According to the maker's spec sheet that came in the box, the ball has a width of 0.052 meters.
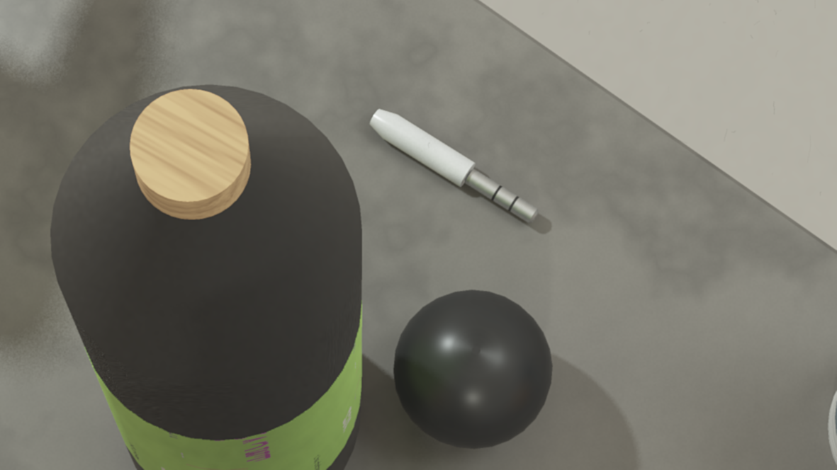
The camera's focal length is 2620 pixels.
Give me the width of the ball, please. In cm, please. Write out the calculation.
Actual size: about 5.2 cm (from the question)
There's nothing to calculate: the width is 5.2 cm.
